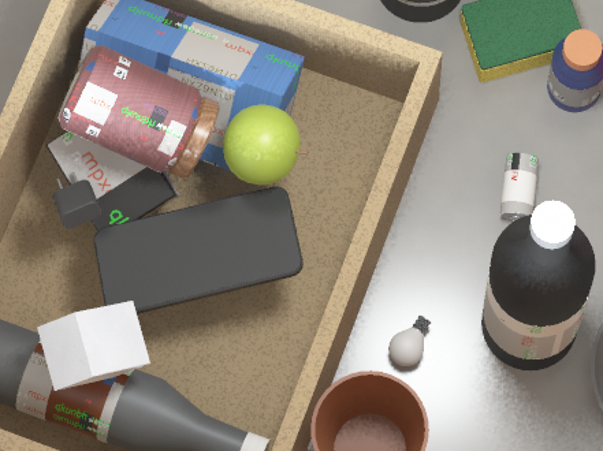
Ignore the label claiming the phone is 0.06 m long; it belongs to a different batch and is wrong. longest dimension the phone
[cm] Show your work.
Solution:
Depth ≈ 211.4 cm
Edge pixels: (100, 275), (295, 228)
Size in the image = √((295 − 100)² + (275 − 228)²) = 201 px
Focal length ≈ 2760 px
Real size = depth × size in the image ÷ focal length = 211.4 × 201 ÷ 2760 = 15.4 cm
